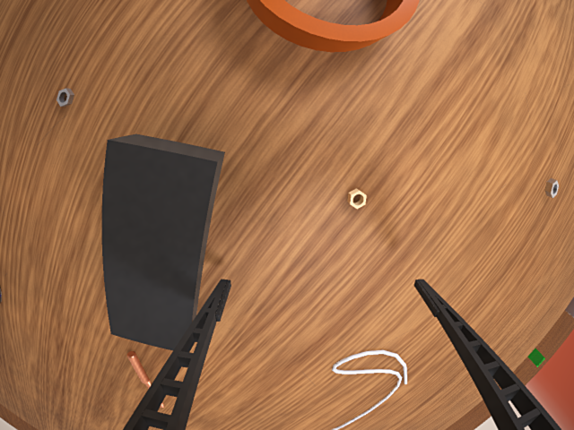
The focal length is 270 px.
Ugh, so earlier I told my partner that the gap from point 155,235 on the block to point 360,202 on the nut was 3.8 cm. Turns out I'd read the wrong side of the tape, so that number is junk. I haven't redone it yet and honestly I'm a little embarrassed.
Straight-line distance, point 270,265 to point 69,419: 41.9 cm.
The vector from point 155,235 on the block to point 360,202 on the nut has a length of 11.3 cm.
